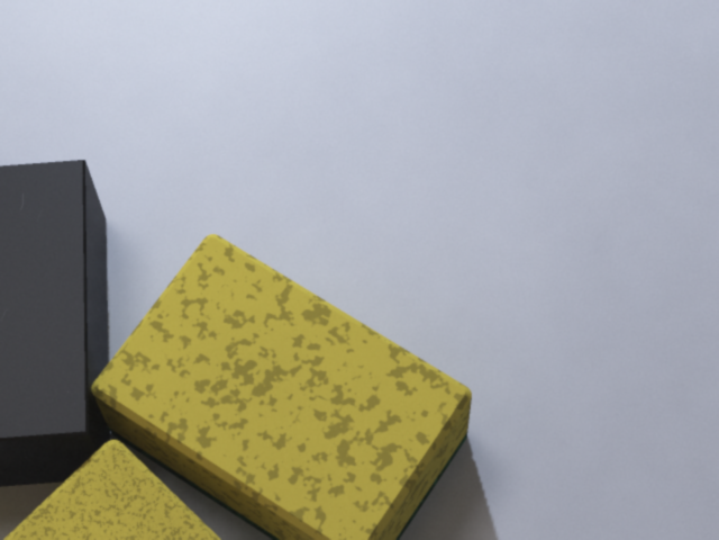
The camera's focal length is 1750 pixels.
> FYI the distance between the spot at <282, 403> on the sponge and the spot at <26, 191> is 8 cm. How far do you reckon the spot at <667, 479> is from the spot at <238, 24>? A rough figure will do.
17 cm.
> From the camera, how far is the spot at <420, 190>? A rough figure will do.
45 cm.
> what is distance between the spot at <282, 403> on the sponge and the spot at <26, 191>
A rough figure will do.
8 cm.
